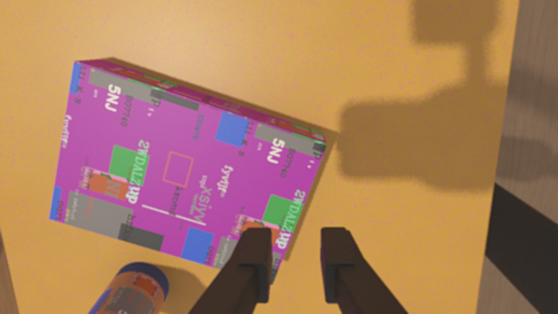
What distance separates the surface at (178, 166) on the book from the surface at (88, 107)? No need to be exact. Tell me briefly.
0.07 m

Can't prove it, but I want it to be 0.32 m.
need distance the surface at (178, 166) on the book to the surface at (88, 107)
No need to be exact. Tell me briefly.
0.07 m or so.

